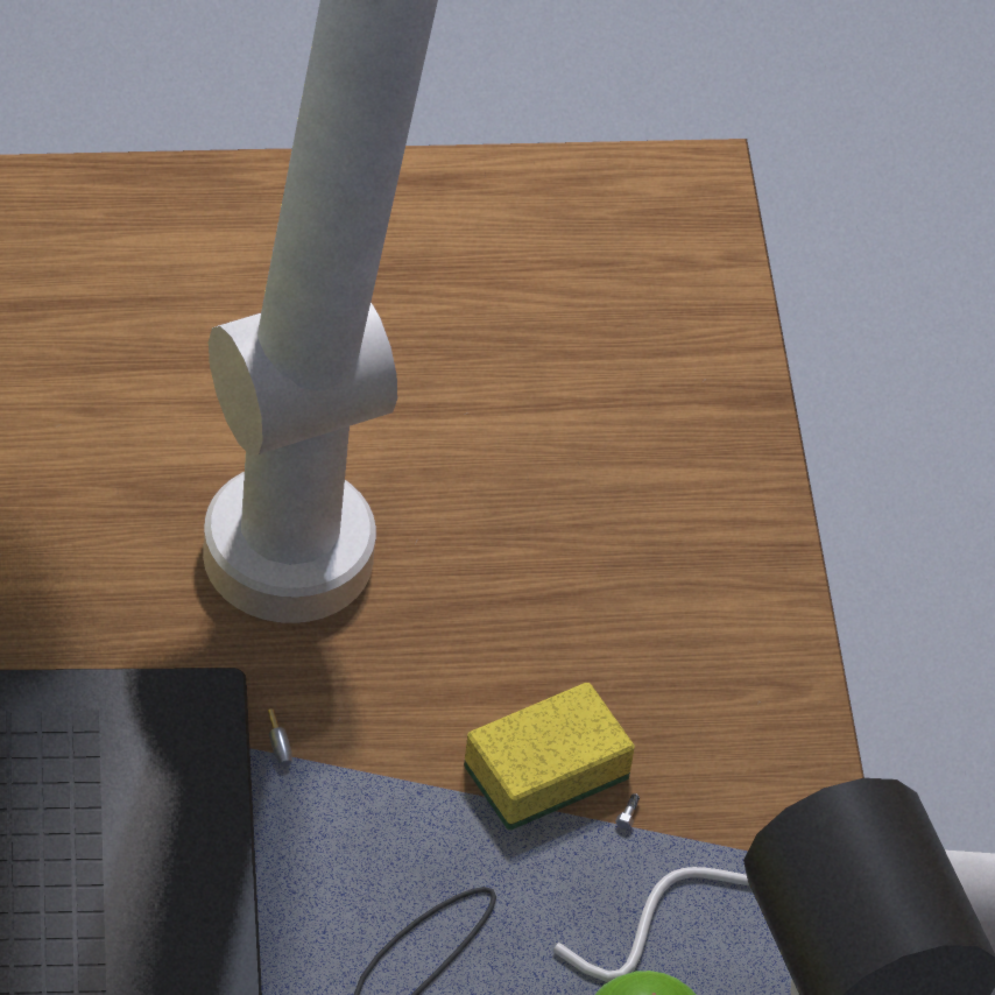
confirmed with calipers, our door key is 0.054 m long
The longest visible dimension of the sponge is 0.1 m.
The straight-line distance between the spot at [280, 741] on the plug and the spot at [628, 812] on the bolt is 0.22 m.
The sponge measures 0.07 m across.
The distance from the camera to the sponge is 3.12 m.
